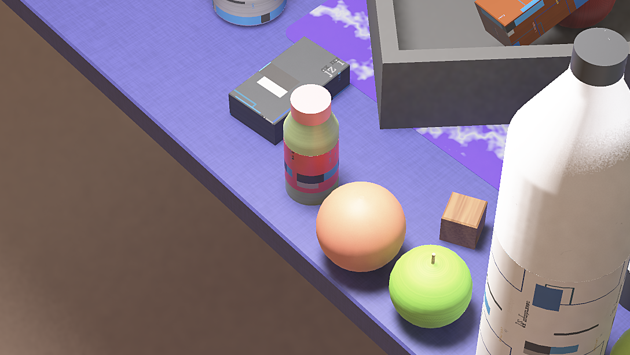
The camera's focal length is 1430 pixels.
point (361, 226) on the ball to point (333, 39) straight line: 26.1 centimeters.
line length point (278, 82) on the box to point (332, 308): 91.7 centimeters.
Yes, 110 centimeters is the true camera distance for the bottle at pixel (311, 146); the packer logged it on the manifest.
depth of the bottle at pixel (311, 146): 110 centimeters.
